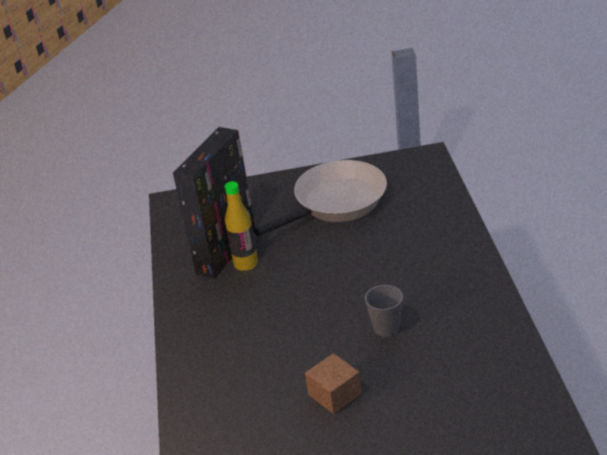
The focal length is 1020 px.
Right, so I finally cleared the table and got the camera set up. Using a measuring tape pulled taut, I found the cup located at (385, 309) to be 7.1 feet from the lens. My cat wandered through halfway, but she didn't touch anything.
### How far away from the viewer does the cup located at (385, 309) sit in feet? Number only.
7.1

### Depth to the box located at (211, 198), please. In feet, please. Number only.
7.8

